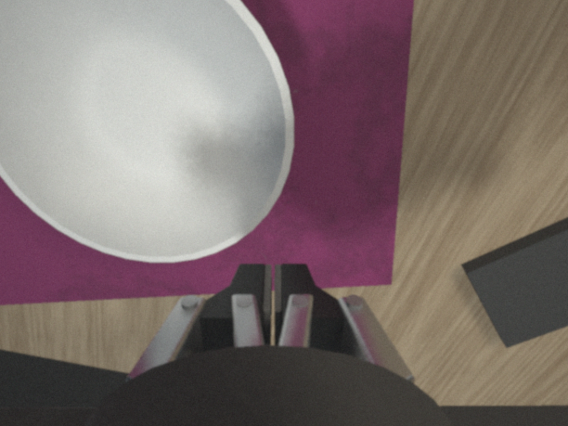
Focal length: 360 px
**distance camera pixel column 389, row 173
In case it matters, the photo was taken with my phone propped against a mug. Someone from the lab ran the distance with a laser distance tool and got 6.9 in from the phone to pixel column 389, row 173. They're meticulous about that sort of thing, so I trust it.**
6.9 in

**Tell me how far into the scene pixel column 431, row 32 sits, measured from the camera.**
5.7 in

